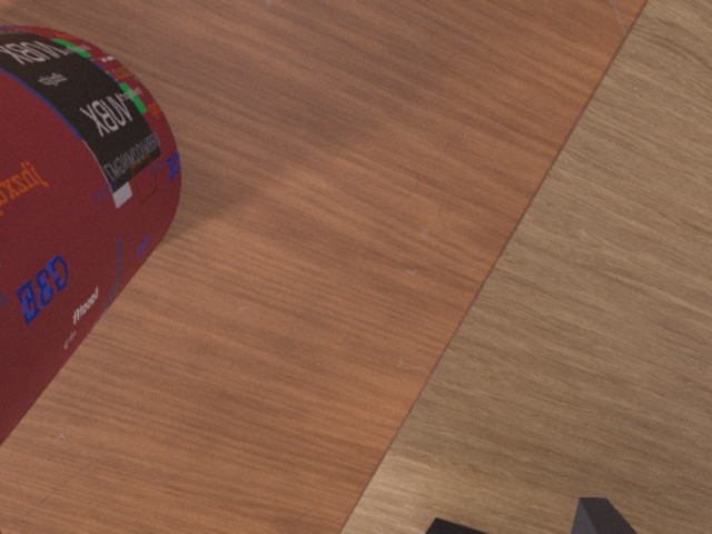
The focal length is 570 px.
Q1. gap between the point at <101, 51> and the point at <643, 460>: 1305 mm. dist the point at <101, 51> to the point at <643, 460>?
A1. 1305 mm

